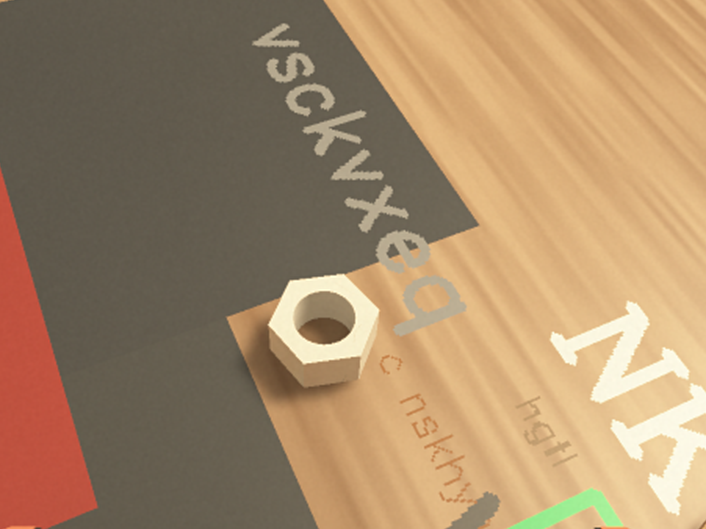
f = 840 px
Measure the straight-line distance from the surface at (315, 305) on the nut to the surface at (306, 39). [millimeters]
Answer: ~75 millimeters.
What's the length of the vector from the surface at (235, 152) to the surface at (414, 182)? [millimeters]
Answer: ~37 millimeters.
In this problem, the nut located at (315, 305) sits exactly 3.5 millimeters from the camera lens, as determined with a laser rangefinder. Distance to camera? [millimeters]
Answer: About 146 millimeters, going by the photo. Is 3.5 millimeters a typo?
